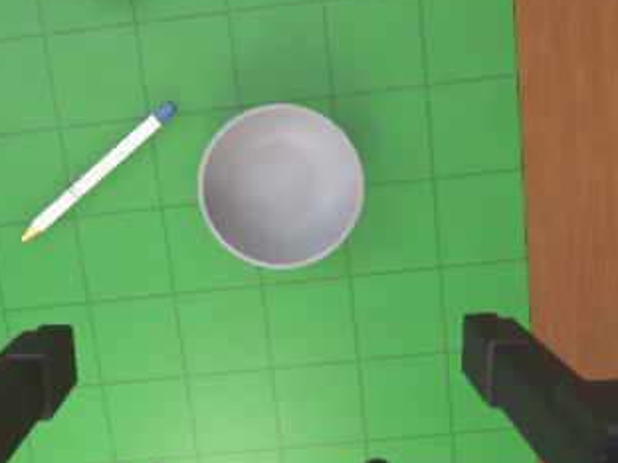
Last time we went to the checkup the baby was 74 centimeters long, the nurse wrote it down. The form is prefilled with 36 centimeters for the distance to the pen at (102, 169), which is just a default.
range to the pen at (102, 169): 32.4 centimeters
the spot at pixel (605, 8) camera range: 67.1 centimeters
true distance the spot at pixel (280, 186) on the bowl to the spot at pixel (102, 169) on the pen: 11.4 centimeters
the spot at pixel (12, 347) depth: 13.1 centimeters
